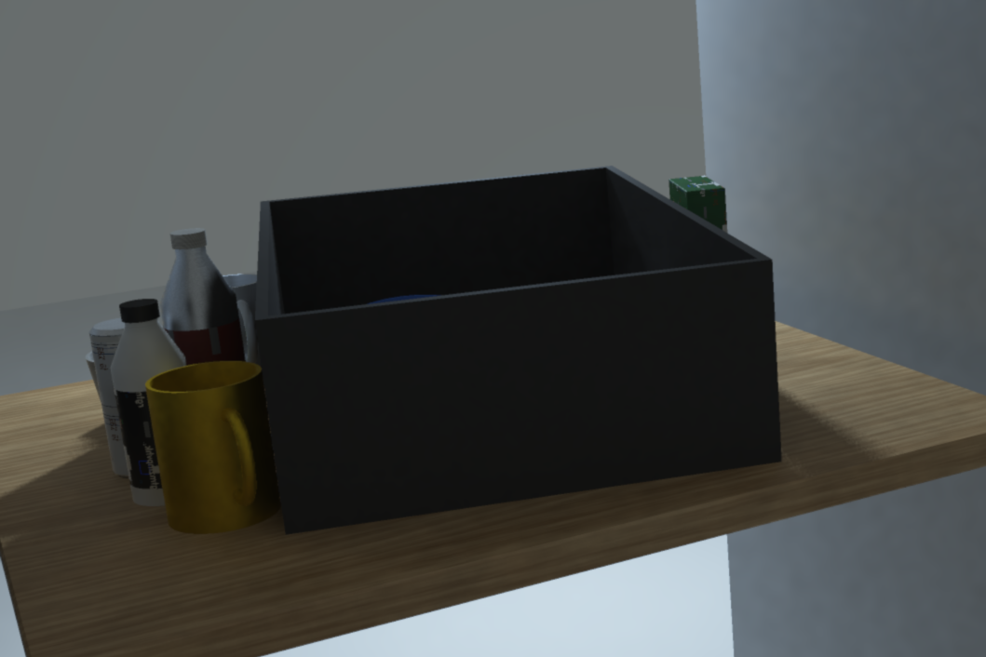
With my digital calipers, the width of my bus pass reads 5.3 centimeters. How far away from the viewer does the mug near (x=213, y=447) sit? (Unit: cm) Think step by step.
True size ≈ 8.6 cm
Edges: (157, 455), (271, 439)
Size in pixels = √((271 - 157)² + (455 - 439)²) = 115 px
Focal length ≈ 1510 px
Depth = focal length · true size / size in pixels = 1510 · 8.6 / 115 = 112.9 cm
